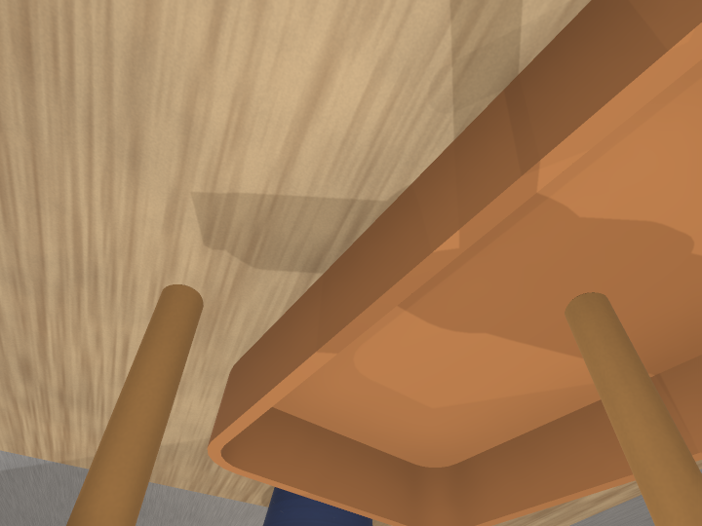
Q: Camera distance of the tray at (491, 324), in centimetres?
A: 17.3 centimeters.
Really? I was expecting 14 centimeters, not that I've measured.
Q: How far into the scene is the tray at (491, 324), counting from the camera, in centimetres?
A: 17.3 centimeters.
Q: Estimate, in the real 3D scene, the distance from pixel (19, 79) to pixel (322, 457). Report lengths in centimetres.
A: 19.2 centimeters.
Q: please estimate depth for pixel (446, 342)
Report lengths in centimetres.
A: 18.2 centimeters.
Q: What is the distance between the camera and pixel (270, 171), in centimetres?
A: 13.7 centimeters.
